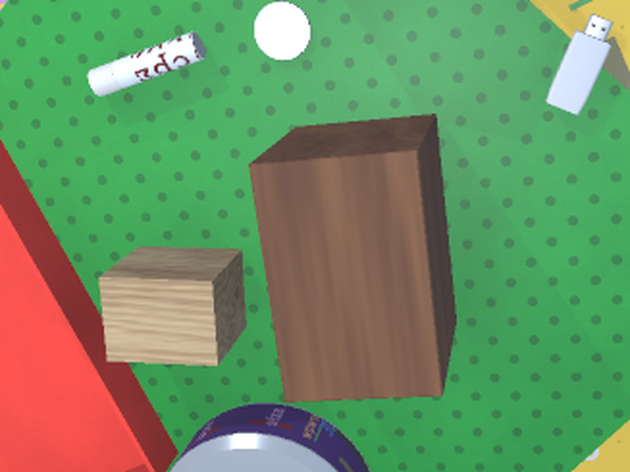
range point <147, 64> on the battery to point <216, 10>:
0.032 metres
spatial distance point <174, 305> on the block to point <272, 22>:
0.109 metres
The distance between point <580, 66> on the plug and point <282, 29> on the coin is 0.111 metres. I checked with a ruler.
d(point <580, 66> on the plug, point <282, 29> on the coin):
0.111 metres
